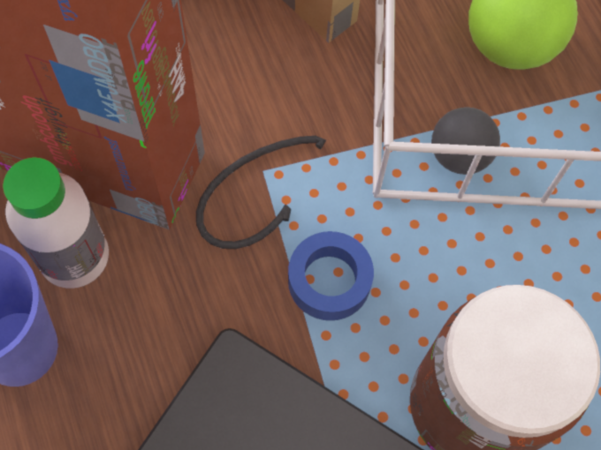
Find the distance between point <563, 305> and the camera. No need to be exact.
Approx. 45 cm

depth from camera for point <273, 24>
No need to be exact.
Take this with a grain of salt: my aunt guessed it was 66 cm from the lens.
Approx. 65 cm

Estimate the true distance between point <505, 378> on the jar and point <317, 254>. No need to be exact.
Approx. 17 cm

